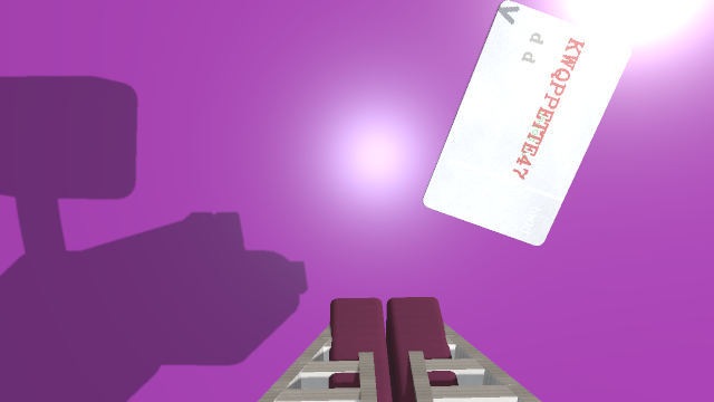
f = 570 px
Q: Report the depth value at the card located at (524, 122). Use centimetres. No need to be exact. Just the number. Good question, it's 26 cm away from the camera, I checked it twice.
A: 26
